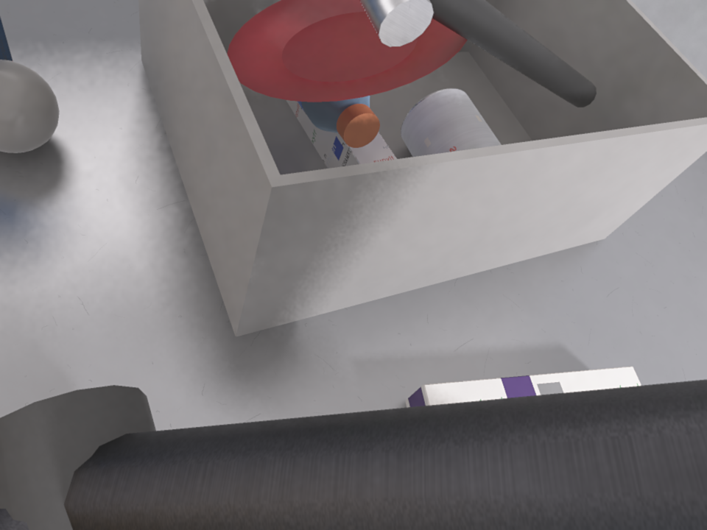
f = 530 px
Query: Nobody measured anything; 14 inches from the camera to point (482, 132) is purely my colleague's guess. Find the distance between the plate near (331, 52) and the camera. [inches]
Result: 15.6
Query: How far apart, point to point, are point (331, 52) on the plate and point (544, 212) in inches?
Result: 8.1
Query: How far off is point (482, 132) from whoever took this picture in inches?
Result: 18.6
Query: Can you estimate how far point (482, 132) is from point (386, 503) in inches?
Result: 14.8
